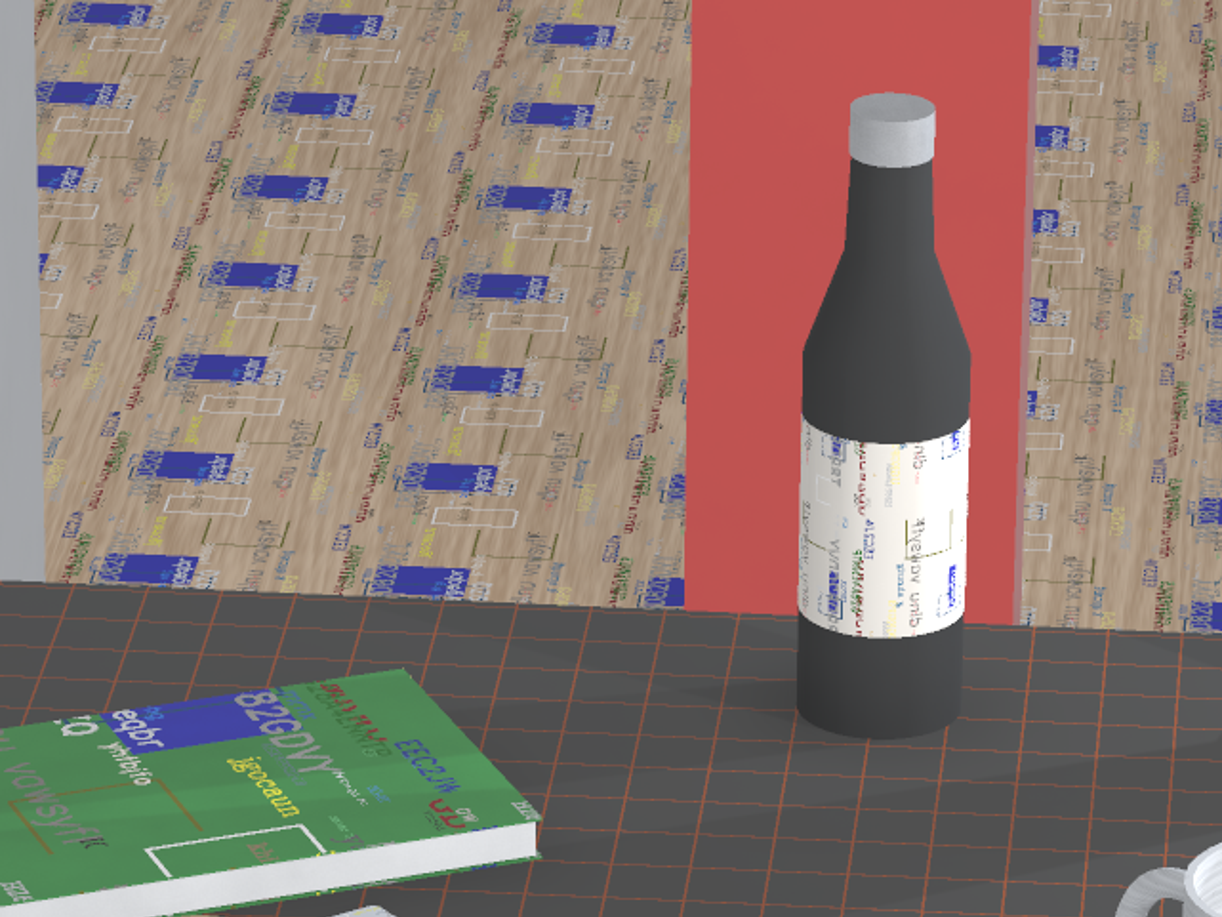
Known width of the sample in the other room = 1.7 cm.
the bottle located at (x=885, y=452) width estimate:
6 cm
